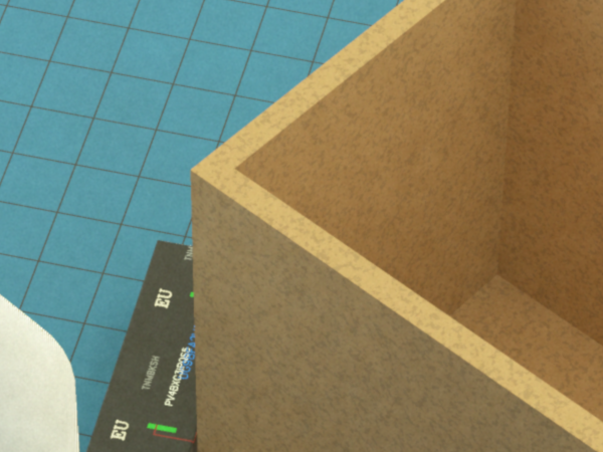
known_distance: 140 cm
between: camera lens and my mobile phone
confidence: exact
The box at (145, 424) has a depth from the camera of 163 cm.
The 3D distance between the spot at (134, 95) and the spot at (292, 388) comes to 32 cm.
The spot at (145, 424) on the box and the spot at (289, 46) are 28 cm apart.
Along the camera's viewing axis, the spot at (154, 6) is 185 cm out.
